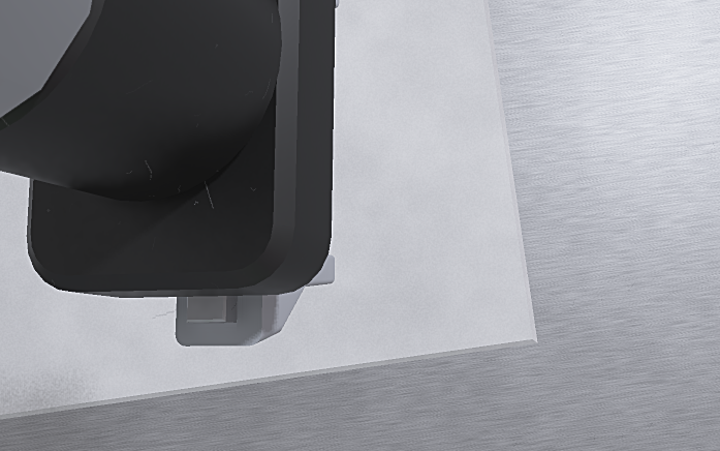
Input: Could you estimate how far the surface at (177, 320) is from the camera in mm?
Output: The depth of the surface at (177, 320) is 285 mm.
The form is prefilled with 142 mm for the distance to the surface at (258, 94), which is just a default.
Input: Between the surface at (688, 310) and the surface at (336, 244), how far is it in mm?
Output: From the surface at (336, 244) to the surface at (688, 310) it is 958 mm.
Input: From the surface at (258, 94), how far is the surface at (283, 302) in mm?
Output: In the real scene, the surface at (258, 94) and the surface at (283, 302) are separated by 65 mm, point to point.
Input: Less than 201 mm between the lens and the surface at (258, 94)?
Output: nope
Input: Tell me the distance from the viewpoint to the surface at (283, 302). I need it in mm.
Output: The camera is separated from the surface at (283, 302) by 292 mm.
